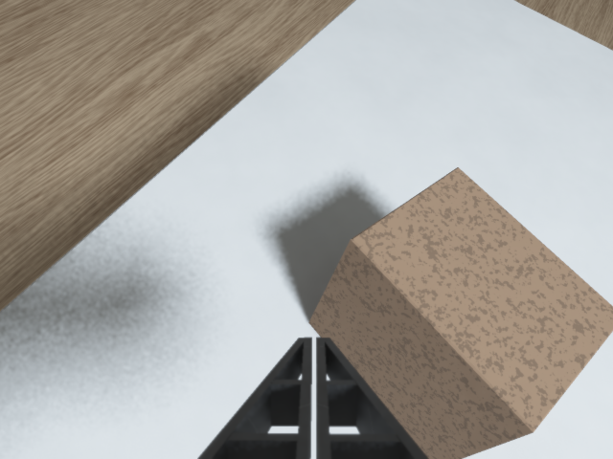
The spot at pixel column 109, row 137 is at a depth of 135 cm.
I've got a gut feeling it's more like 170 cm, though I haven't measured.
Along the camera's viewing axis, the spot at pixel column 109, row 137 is 135 cm out.
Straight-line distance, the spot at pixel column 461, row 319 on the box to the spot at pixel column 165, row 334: 16 cm.
